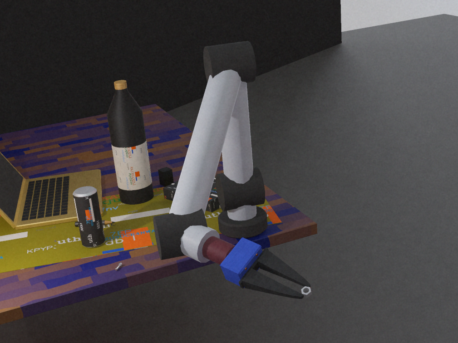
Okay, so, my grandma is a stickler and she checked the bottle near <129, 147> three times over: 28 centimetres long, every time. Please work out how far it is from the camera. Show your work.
Actual span ≈ 28.0 cm (your figure)
Edge pixels: (120, 80), (137, 203)
Span in the image = √((137 − 120)² + (203 − 80)²) = 124 px
Focal length ≈ 720 px
Depth = focal length × actual span / span in the image = 720 × 28.0 / 124 = 162.6 cm
